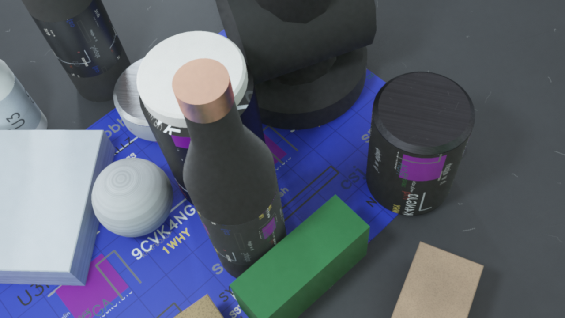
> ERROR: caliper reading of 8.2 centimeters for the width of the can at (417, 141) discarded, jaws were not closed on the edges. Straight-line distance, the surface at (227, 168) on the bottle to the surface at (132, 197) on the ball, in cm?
approx. 14.8 centimeters
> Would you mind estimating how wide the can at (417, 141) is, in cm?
approx. 7.2 centimeters
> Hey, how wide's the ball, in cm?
approx. 6.4 centimeters
